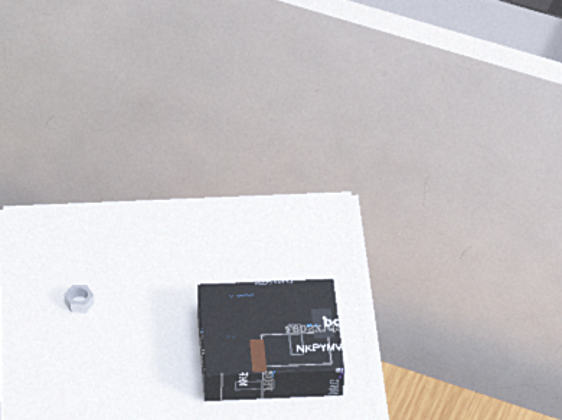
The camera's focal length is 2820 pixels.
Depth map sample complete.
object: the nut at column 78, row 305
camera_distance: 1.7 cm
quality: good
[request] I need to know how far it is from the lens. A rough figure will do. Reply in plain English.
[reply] I think there's been a mix-up: it looks like 1.7 meters, not 1.7 cm.
